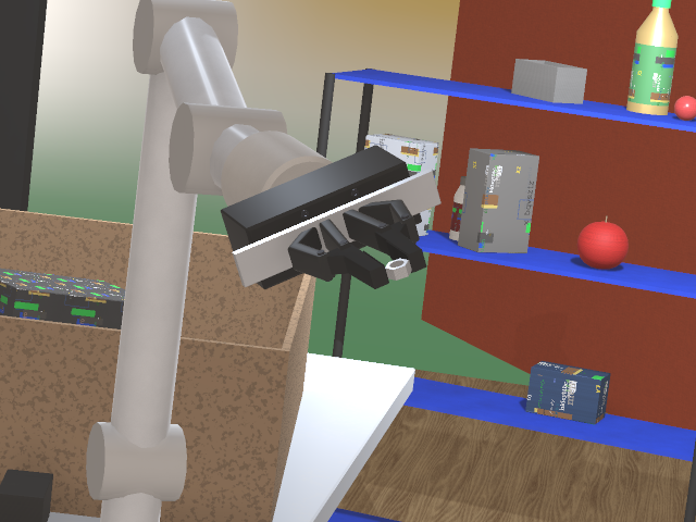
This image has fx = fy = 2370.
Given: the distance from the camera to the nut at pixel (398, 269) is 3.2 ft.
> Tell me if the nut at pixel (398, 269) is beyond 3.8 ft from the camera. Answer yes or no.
no
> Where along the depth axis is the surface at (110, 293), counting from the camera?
roughly 5.7 ft
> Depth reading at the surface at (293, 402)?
roughly 5.6 ft
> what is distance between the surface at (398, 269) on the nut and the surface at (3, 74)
roughly 9 ft
